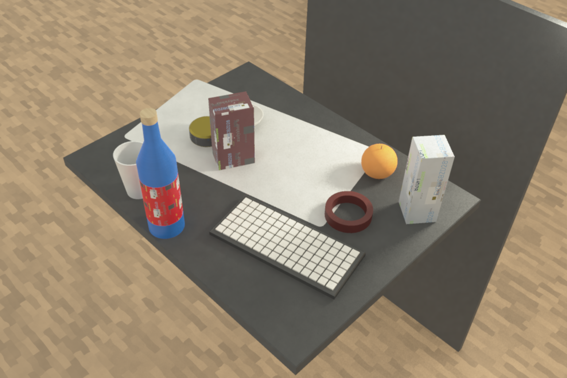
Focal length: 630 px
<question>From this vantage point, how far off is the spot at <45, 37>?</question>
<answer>3594 millimetres</answer>
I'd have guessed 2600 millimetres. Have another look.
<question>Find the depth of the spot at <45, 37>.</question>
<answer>3594 millimetres</answer>
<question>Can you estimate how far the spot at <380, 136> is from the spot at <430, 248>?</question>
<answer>670 millimetres</answer>
